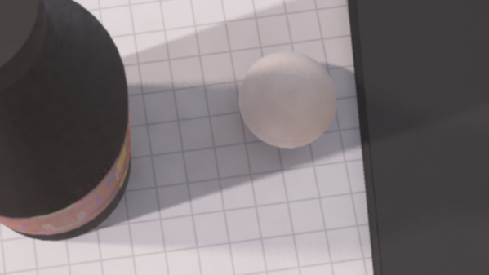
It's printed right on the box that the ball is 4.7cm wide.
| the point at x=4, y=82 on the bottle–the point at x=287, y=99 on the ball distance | 27.7cm |
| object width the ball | 4.7cm |
